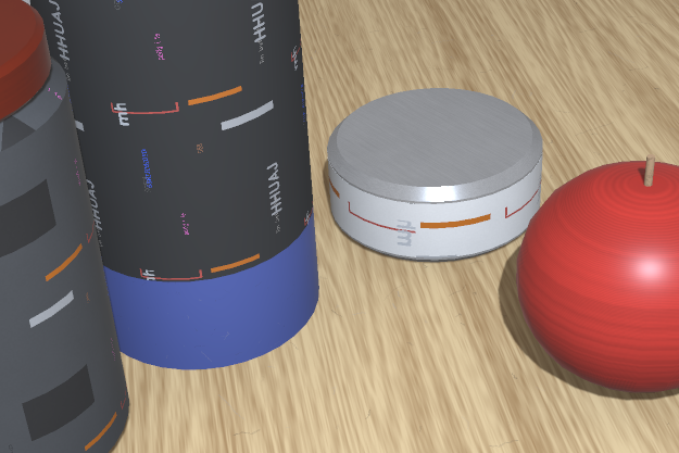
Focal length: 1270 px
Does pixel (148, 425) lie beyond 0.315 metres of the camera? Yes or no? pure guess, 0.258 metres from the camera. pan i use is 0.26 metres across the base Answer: Yes.
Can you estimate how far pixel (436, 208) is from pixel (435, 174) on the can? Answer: Roughly 0.015 metres.
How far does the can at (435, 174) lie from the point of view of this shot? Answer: Roughly 0.489 metres.
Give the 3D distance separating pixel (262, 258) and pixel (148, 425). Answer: Roughly 0.07 metres.
